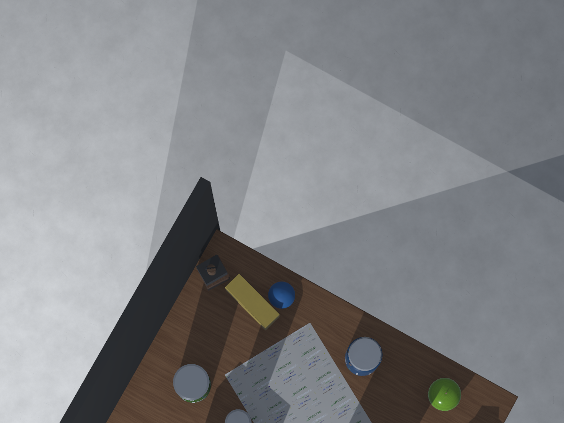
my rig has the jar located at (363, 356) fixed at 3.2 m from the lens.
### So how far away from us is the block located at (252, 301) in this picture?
3.27 m

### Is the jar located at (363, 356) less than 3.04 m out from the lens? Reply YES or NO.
NO

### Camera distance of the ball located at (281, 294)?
3.28 m

